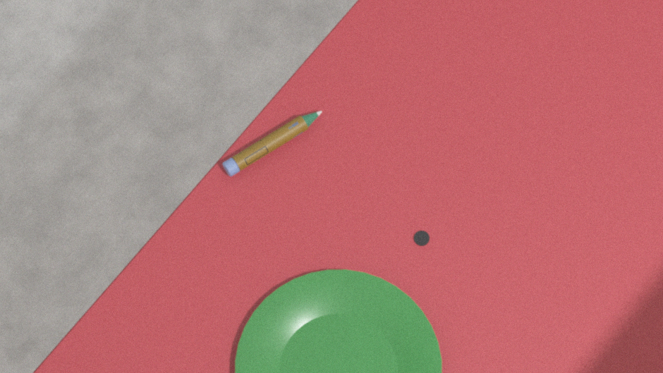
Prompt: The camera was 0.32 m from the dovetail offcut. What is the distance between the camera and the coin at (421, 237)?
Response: ~2.87 m

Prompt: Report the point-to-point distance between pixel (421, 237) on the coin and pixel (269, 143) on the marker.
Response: ~0.21 m

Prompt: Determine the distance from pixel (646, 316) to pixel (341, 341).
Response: ~0.35 m

